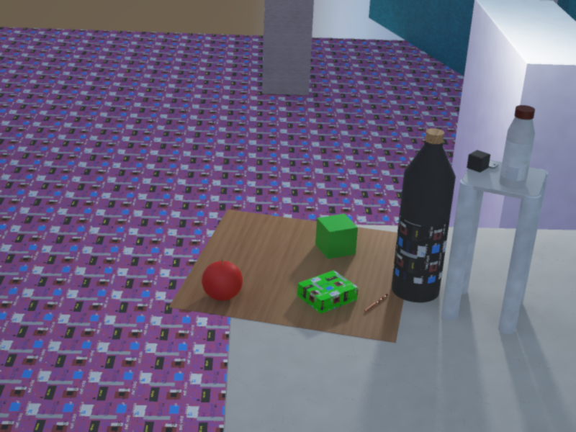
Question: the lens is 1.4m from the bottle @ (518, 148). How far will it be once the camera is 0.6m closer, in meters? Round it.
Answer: 0.8m

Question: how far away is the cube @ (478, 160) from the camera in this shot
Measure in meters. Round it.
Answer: 1.5m

